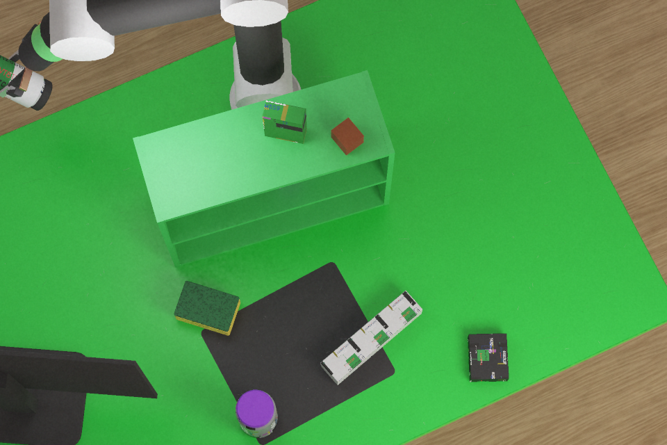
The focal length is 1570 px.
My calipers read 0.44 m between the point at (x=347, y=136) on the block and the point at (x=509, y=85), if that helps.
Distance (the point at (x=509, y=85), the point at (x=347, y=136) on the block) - 0.44 m.
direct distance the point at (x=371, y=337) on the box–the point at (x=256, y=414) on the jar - 0.23 m.
